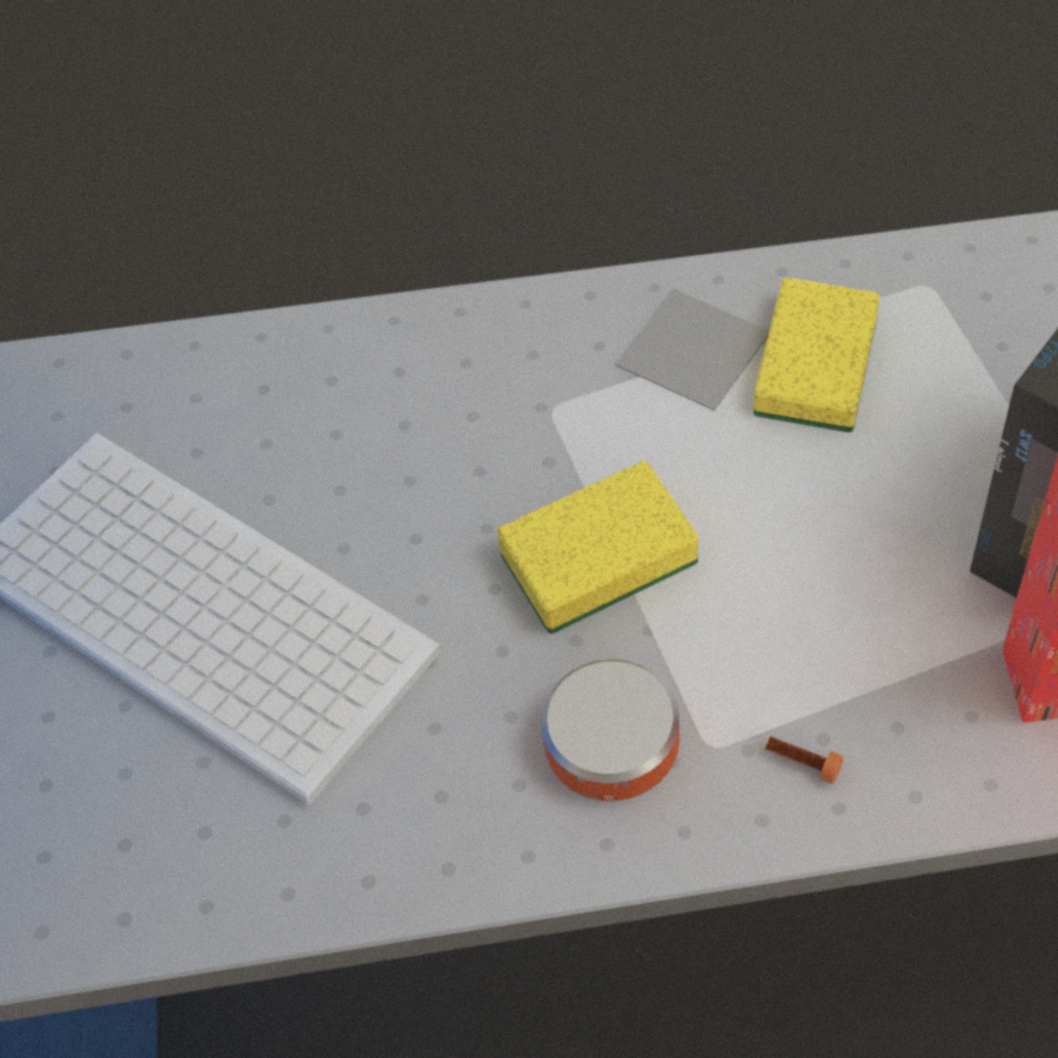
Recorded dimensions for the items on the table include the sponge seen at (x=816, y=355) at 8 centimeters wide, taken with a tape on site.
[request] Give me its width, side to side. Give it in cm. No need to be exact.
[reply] 8 centimeters
